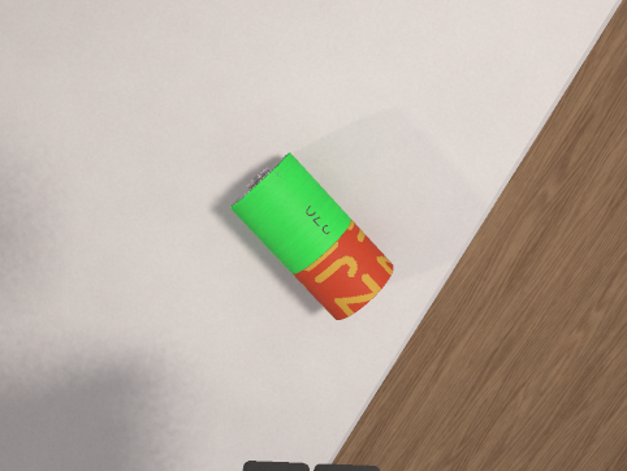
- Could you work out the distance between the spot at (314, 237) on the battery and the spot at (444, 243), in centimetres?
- Approx. 5 cm.
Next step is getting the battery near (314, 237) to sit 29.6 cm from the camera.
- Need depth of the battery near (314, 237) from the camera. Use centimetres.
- Approx. 19.8 cm.
